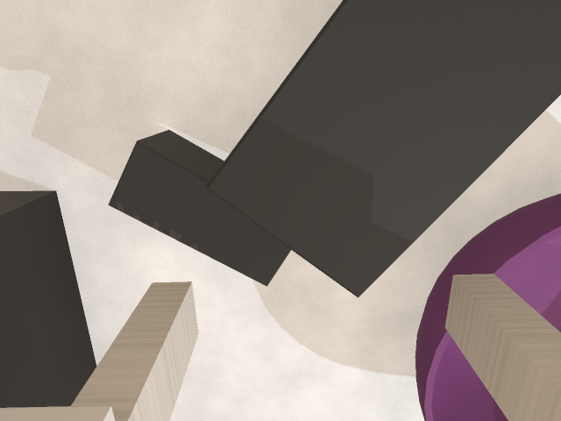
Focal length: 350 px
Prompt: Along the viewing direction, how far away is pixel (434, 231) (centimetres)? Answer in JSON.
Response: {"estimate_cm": 19.3}

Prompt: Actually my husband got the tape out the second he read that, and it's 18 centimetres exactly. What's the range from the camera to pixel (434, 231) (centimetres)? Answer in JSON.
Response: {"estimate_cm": 18}

